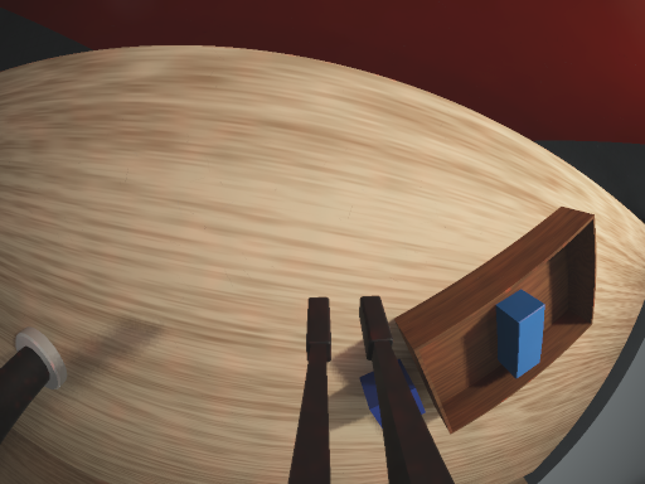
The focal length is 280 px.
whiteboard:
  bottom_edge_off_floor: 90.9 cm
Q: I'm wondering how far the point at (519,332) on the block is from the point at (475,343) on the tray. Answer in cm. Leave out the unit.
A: 5.7
